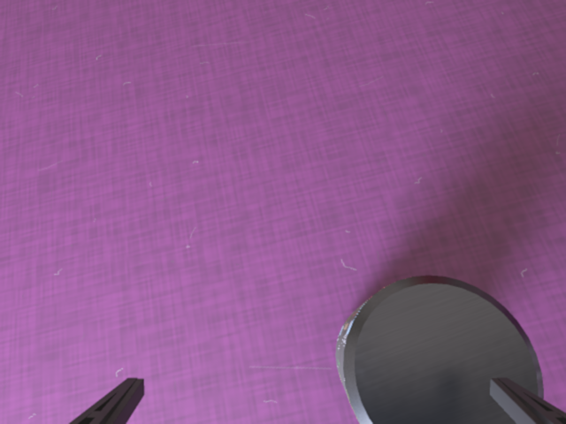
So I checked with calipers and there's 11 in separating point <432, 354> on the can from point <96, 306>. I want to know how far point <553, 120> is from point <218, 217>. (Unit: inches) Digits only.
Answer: 12.5
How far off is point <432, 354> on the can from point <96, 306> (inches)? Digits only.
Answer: 11
